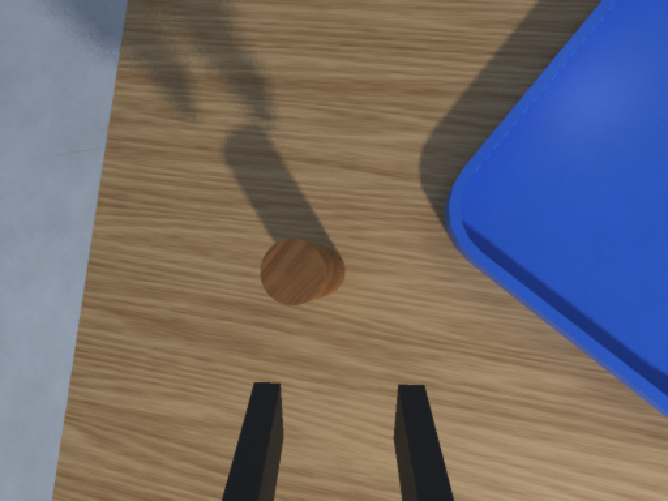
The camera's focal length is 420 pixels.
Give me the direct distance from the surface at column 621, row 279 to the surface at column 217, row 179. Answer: That's roughly 23.5 cm.
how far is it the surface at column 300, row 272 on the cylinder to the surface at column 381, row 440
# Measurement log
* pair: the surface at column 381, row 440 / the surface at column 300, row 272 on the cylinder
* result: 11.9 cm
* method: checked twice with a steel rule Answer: From what you told me, 11.9 cm.
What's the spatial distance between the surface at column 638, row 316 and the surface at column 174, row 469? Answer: I get 27.8 cm.
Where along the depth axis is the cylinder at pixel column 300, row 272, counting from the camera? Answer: 18.4 cm from the camera.
